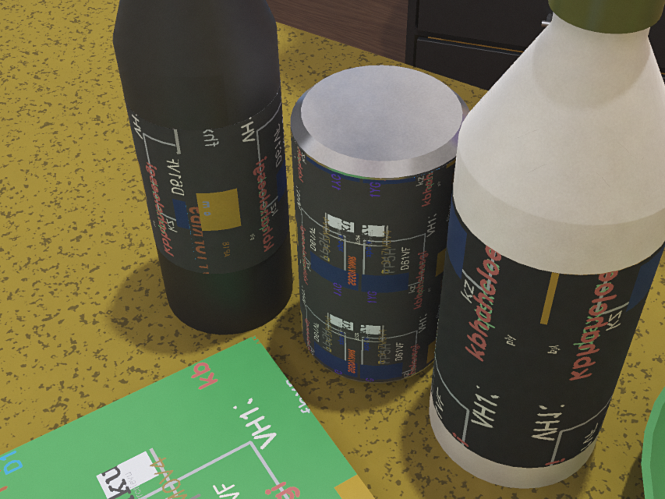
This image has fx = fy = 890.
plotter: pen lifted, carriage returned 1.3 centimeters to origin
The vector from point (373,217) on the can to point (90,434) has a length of 15 centimeters.
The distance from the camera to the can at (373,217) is 31 centimeters.
